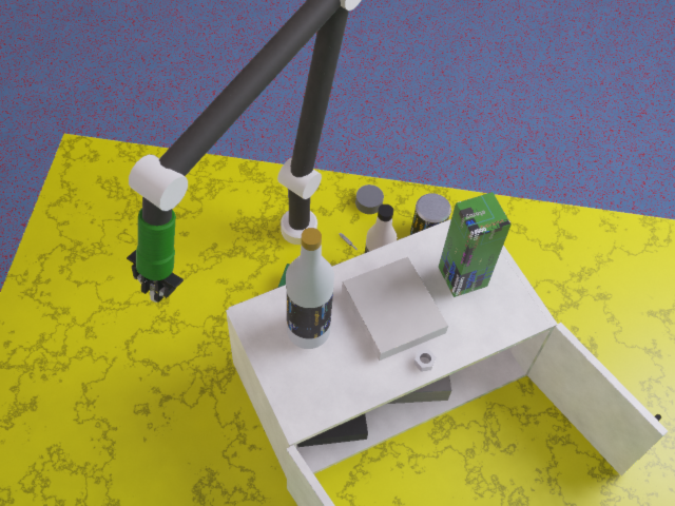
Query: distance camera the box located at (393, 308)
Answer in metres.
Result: 1.52
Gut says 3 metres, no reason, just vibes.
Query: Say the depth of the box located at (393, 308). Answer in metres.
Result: 1.52
